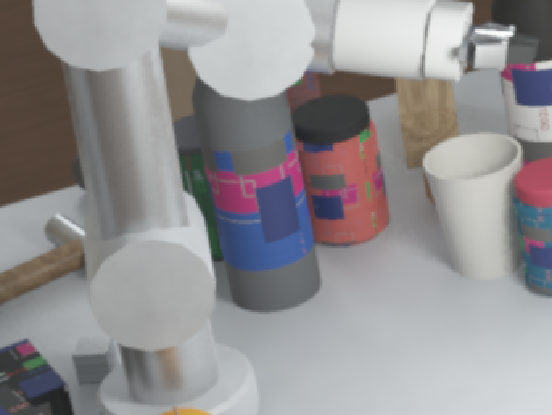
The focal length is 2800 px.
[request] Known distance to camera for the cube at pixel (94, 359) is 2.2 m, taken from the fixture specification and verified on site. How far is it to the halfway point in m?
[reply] 1.1
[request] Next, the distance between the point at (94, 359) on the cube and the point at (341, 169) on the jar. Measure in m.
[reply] 0.27
